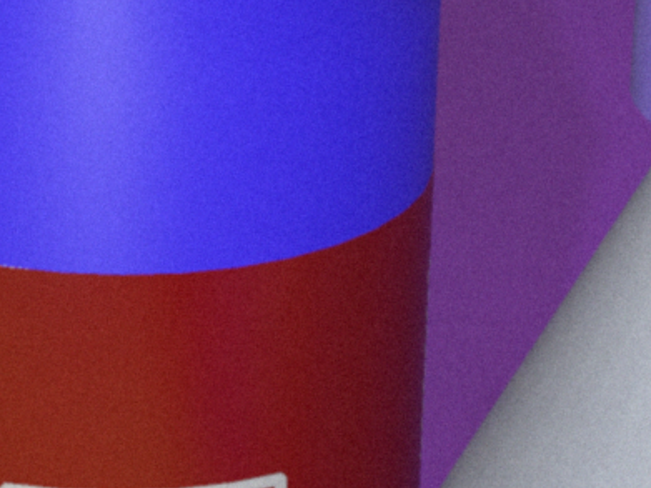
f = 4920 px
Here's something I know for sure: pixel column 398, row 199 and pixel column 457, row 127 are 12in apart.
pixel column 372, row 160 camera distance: 17.5in.
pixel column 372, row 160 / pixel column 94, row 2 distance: 1.2in.
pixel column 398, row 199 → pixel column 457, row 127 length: 12in.
